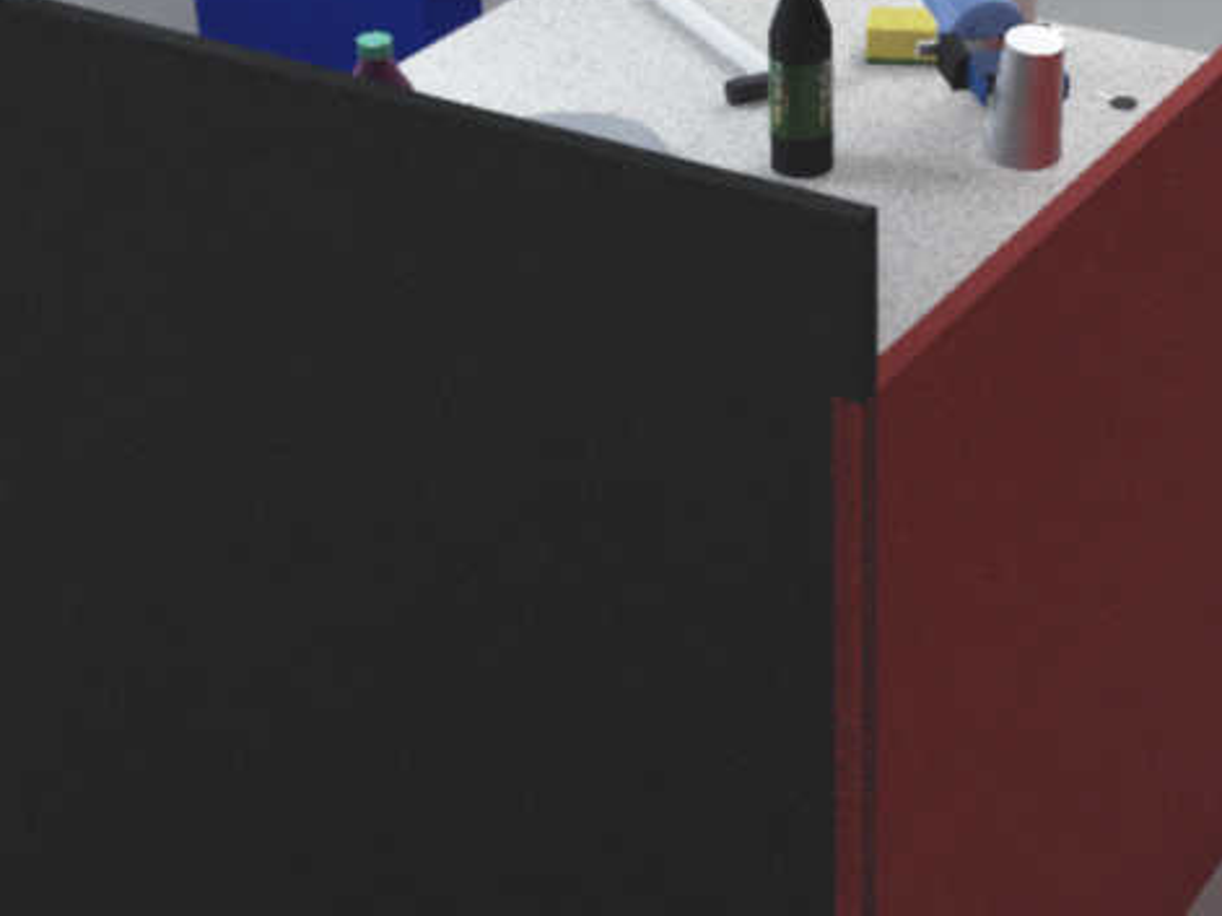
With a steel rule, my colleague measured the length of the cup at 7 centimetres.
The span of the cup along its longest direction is 7 centimetres.
